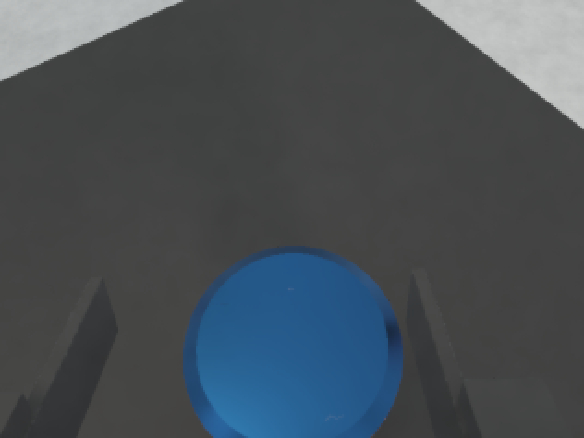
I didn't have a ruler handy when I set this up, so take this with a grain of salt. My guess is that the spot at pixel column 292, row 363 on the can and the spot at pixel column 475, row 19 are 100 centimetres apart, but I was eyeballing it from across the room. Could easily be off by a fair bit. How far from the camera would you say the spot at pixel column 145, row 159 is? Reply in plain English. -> Somewhere near 31.3 centimetres.
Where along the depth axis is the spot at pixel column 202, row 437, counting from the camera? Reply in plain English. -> Somewhere near 23.8 centimetres.
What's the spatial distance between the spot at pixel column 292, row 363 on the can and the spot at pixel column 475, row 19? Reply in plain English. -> It's about 178.5 centimetres.
